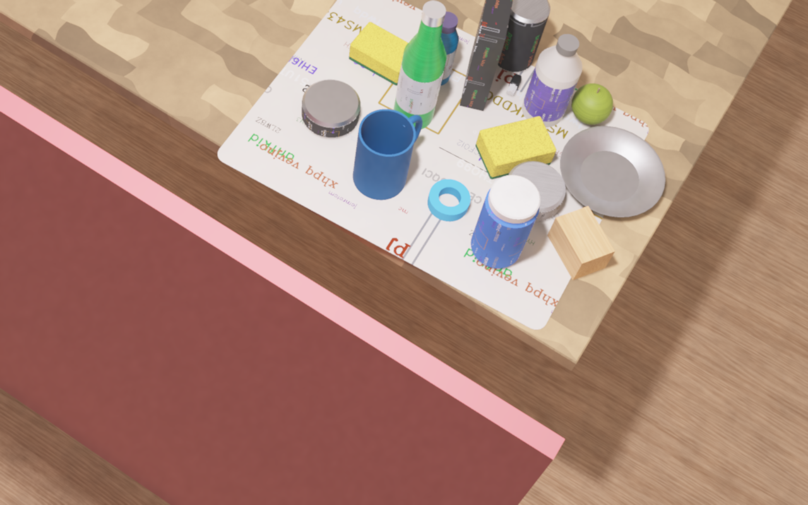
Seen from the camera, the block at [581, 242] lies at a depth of 145 cm.
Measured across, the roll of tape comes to 6 cm.
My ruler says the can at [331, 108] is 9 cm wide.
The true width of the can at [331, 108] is 9 cm.
